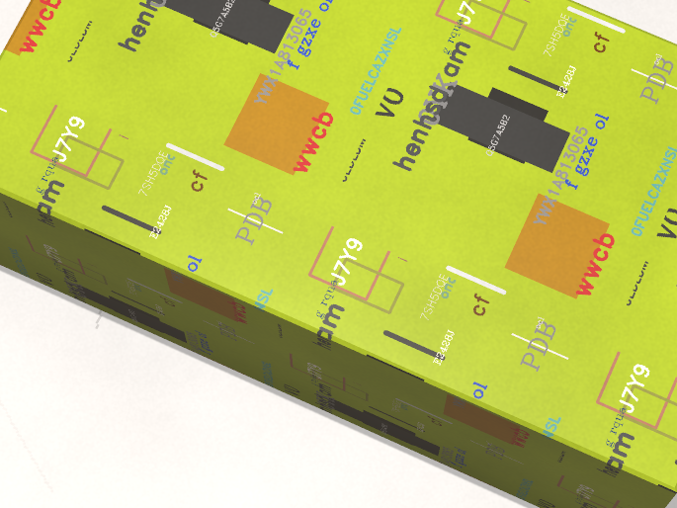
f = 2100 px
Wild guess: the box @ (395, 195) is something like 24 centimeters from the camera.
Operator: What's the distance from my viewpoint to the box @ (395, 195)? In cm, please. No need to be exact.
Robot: 42
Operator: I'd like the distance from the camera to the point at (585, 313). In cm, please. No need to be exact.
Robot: 41
